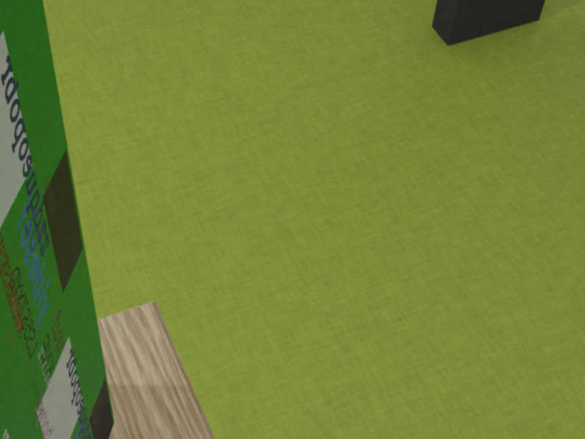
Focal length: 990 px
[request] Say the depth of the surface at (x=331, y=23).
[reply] 178.2 centimetres.
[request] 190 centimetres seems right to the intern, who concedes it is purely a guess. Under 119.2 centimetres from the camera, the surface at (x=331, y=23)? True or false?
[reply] False.
